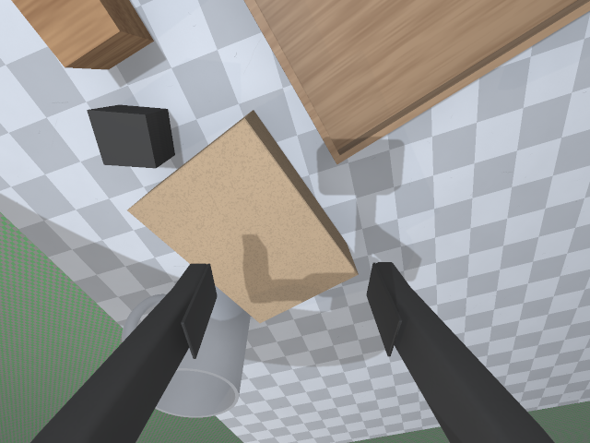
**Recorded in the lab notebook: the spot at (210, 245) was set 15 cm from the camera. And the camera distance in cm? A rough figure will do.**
The stated value is 15 cm.

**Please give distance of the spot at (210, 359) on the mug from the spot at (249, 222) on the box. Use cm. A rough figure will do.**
I get 9 cm.

